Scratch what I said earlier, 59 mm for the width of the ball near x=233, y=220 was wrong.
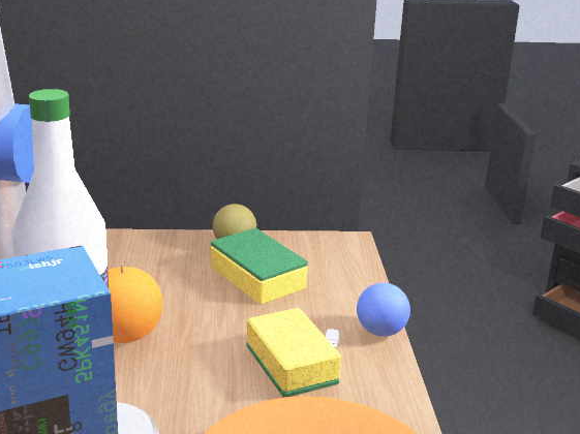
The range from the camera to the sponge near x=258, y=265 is 937 mm.
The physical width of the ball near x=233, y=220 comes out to 51 mm.
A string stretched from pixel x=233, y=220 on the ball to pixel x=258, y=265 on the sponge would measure 101 mm.
